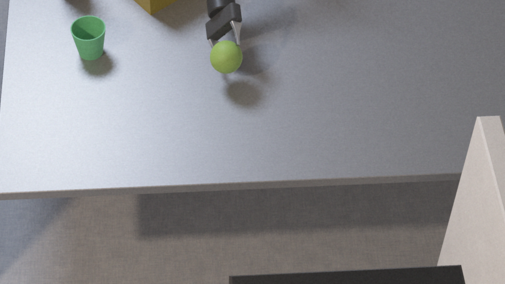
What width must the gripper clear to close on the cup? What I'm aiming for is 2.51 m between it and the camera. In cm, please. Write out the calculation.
Depth ≈ 292.0 cm
Endpoints: (72, 38), (104, 38)
Apparent size = 104 − 72 = 32 px
Focal length ≈ 1150 px
True size = depth × apparent size ÷ focal length = 292.0 × 32 ÷ 1150 = 8.1 cm
